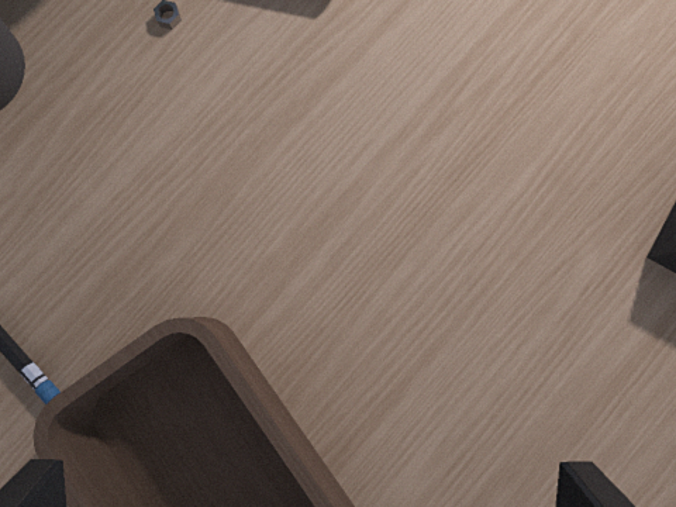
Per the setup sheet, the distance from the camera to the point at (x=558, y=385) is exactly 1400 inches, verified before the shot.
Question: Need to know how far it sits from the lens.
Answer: That 1400 inches doesn't fit this picture. I'd estimate 11.7 inches.

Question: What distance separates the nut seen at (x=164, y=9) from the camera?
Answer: About 12.2 inches from the camera.

